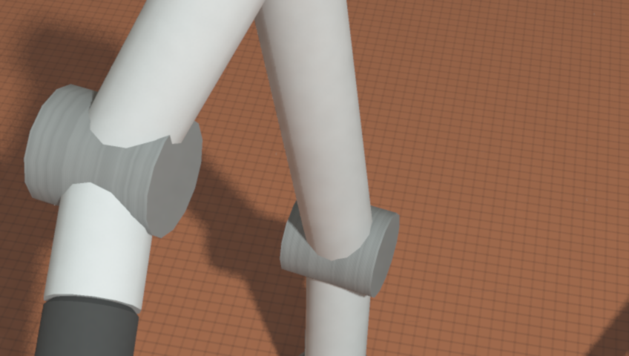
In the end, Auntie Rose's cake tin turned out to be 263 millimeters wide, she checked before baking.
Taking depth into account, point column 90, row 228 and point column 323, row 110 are 140 millimeters apart.
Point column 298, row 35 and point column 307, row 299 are 310 millimeters apart.
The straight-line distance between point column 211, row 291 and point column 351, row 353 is 202 millimeters.
